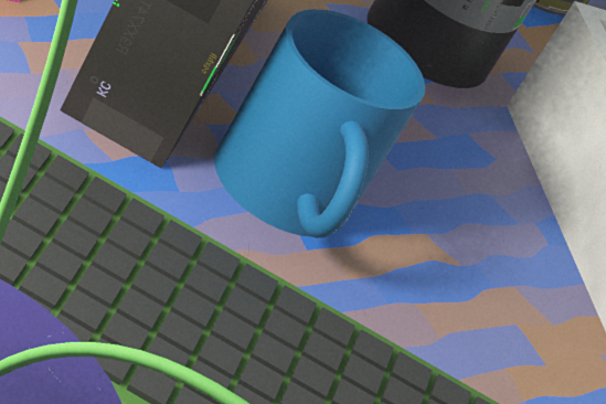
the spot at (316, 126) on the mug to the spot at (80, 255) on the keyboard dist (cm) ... 13.6
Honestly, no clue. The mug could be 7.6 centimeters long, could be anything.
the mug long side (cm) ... 10.7
